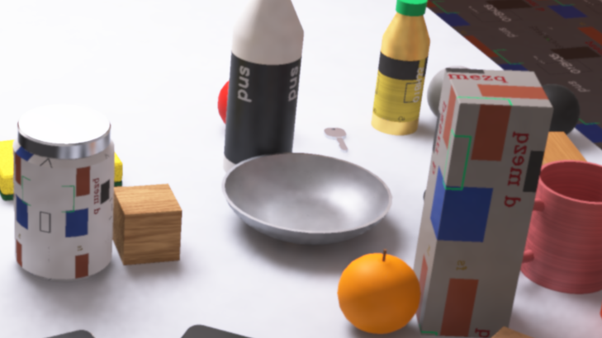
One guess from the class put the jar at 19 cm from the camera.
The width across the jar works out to 8 cm.
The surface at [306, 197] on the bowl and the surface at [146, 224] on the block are 19.6 cm apart.
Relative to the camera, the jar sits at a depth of 110.9 cm.
